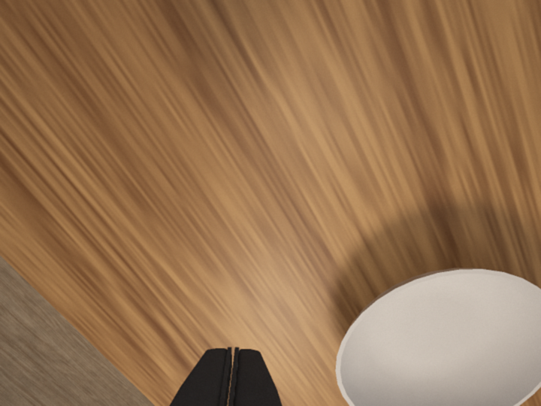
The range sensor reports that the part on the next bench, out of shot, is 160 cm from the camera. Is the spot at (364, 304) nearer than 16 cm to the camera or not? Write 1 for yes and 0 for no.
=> 0
